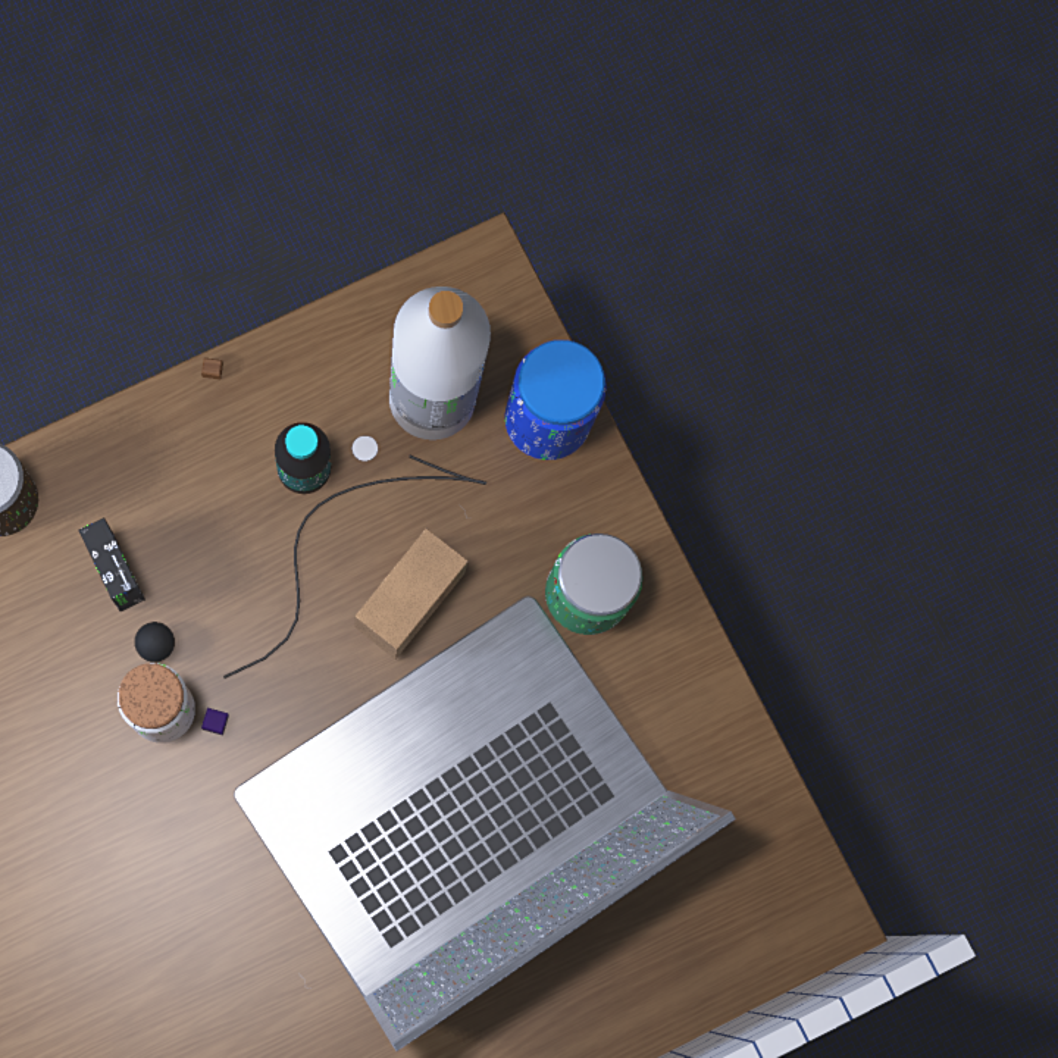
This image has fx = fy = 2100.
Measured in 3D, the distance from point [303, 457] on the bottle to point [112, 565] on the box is 21 centimetres.
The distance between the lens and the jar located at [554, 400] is 199 centimetres.
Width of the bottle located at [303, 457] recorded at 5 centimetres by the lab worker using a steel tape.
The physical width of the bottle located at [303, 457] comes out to 5 centimetres.
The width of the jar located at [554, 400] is 8 centimetres.
